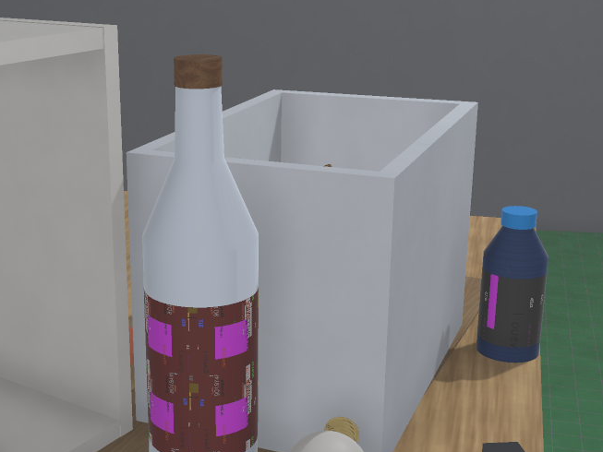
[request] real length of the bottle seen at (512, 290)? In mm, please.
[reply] 142 millimeters
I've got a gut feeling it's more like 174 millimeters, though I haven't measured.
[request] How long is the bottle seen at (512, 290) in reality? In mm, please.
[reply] 142 millimeters
